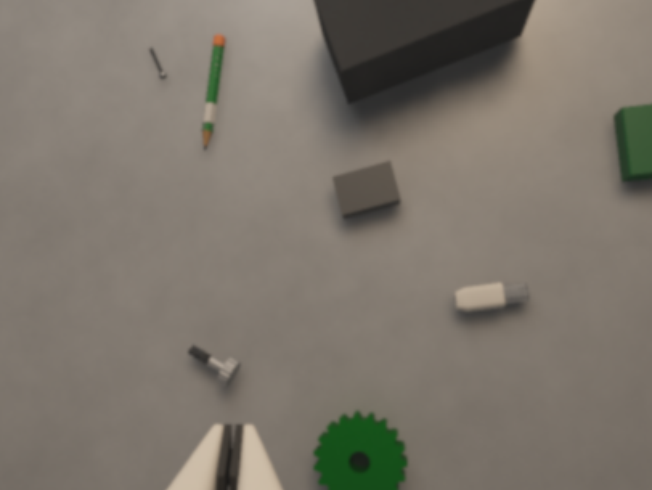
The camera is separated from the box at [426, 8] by 39.8 cm.
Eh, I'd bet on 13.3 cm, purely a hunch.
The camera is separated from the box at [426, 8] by 39.8 cm.
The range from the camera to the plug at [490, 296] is 40.9 cm.
